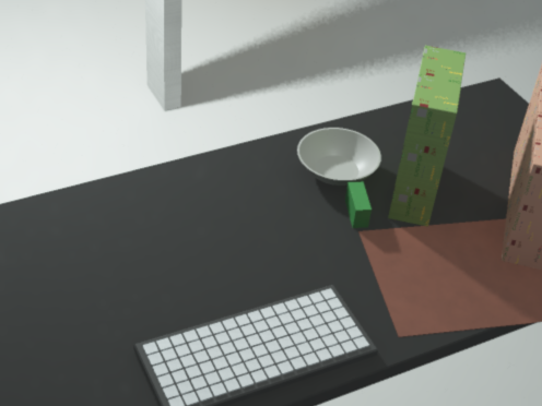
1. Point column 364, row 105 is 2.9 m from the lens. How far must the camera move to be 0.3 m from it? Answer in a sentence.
It works out to 2.6 m.
